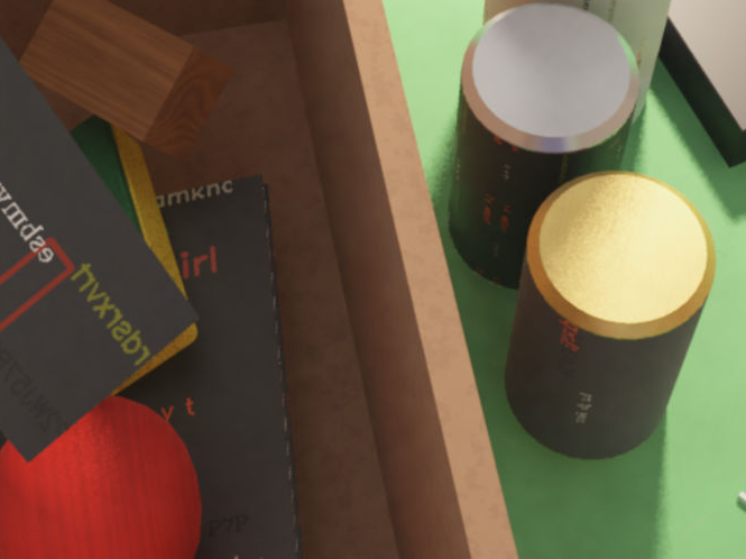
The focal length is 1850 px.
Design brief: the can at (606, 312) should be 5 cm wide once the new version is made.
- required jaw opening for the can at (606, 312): 6.4 cm
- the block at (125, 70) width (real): 4.1 cm
